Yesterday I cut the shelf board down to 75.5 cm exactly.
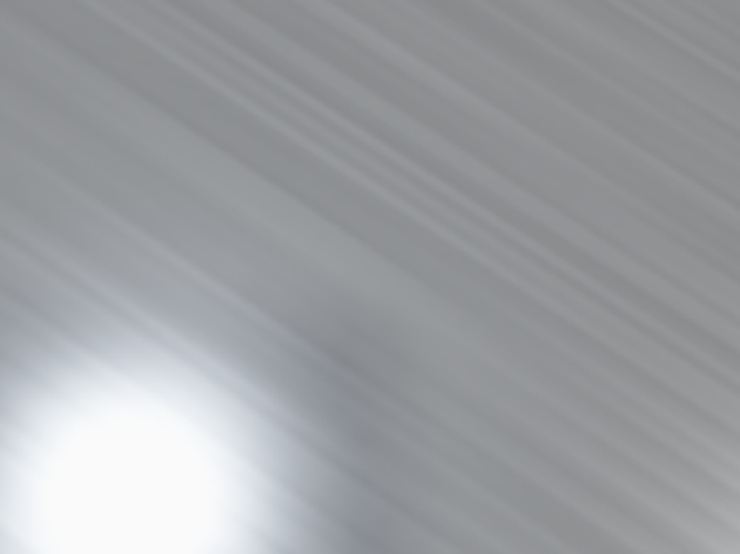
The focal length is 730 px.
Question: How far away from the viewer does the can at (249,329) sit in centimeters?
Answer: 3.5 centimetres

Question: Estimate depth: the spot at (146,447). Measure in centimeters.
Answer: 3.2 centimetres

